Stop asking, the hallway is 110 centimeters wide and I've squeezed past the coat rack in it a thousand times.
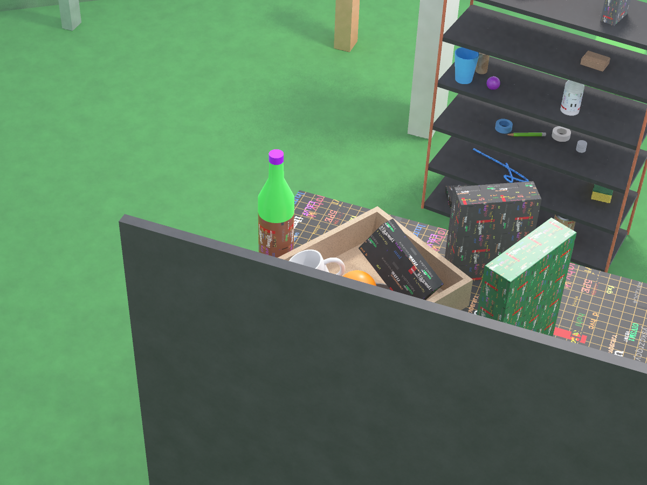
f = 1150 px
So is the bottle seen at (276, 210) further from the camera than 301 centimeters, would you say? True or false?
False.
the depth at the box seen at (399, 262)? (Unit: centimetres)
236
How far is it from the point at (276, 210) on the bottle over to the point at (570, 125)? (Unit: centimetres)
126
